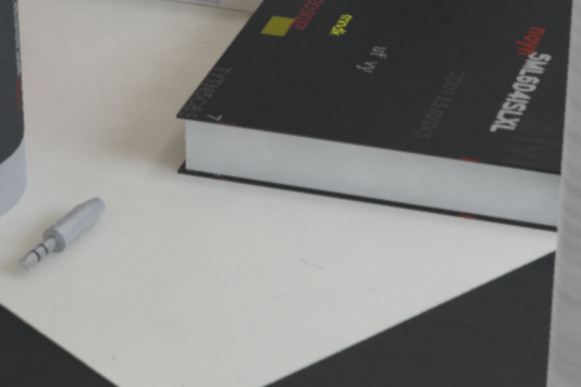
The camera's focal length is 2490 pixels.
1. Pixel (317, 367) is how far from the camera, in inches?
22.9 in
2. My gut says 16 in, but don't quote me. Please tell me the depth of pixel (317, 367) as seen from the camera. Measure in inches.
22.9 in
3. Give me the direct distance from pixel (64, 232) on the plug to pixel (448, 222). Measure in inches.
3.9 in
